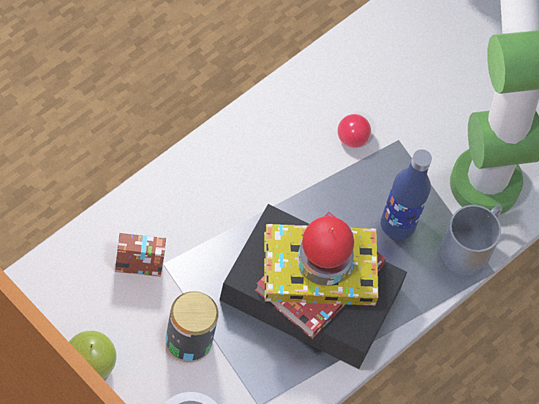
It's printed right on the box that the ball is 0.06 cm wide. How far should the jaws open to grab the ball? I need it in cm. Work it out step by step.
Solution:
0.06 cm can't be right, so I'll go by the picture.
Depth ≈ 378.1 cm
Opposite edges: (337, 130), (370, 130)
Span in pixels = 370 − 337 = 33 px
Focal length ≈ 2290 px
Real span = depth × span in pixels / focal length = 378.1 × 33 / 2290 = 5.4 cm
